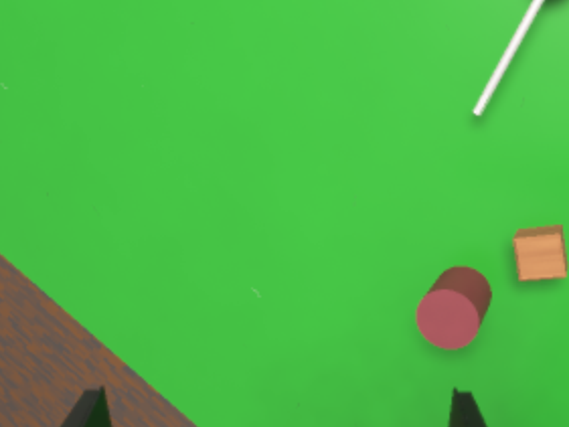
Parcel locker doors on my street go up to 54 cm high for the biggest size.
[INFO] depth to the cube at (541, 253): 27 cm.
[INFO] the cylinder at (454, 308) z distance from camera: 28 cm.
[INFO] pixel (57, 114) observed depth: 41 cm.
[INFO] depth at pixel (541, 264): 27 cm.
